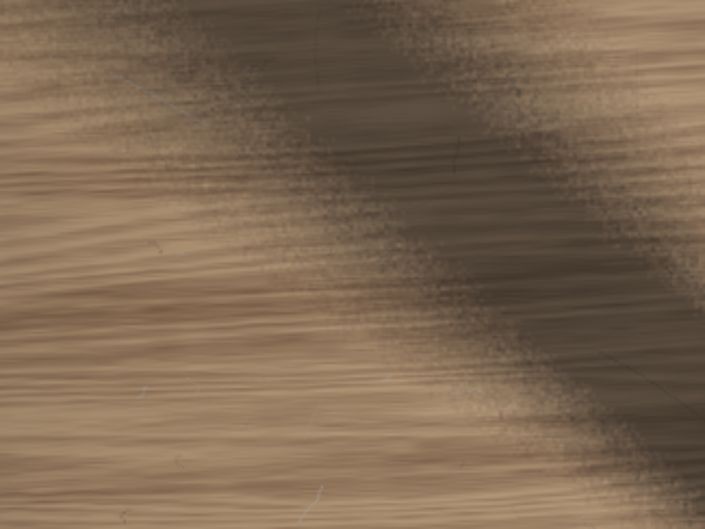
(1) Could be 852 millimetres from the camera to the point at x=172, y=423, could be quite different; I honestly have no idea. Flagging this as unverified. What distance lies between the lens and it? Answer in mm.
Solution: 447
